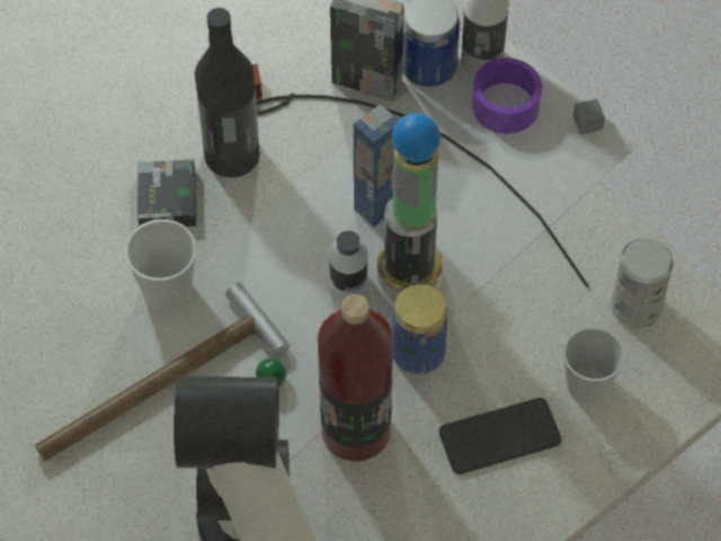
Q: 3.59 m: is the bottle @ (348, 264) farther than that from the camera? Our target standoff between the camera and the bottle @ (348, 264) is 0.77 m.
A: No
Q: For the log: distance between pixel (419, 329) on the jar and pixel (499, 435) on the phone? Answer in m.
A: About 0.17 m
